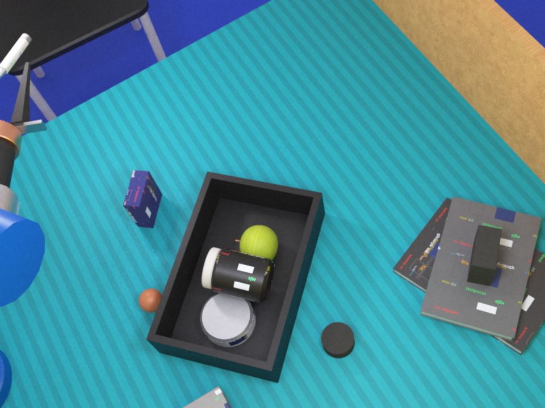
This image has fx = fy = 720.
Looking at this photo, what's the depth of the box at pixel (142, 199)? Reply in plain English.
The depth is 1.204m.
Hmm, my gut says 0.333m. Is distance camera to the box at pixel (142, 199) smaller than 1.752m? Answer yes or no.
Yes.
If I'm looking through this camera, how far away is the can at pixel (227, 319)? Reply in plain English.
It's roughly 1.13m from the lens.
